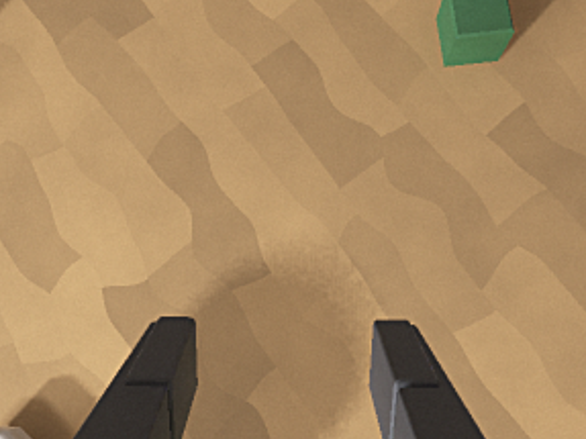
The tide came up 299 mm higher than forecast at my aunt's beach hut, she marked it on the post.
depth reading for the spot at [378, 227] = 237 mm.
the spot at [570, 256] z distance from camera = 228 mm.
